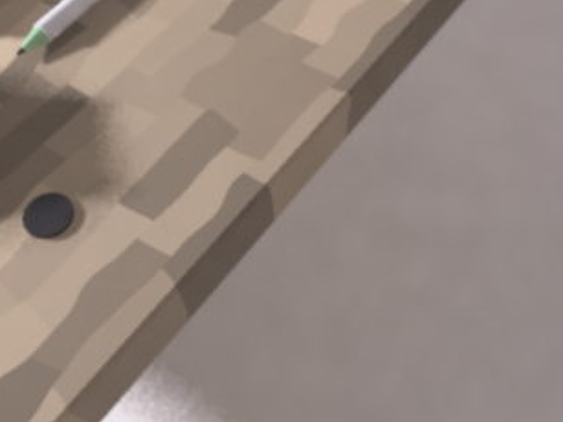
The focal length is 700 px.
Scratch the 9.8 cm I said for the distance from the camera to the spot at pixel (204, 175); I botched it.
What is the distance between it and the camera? Roughly 27.7 cm
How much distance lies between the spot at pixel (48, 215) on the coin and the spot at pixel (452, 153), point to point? Roughly 84.3 cm
